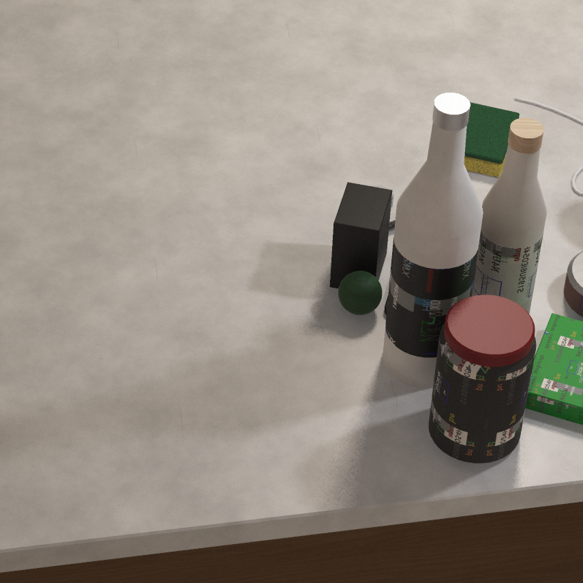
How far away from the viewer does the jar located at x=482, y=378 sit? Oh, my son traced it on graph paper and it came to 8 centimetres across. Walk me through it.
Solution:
True size = 8.0 cm (given)
Edge pixels: (435, 373), (529, 384)
Apparent size = sqrt((529 - 435)^2 + (384 - 373)^2) = 95 px
Focal length ≈ 1710 px
Depth = focal length * true size / apparent size = 1710 * 8.0 / 95 = 144.0 cm
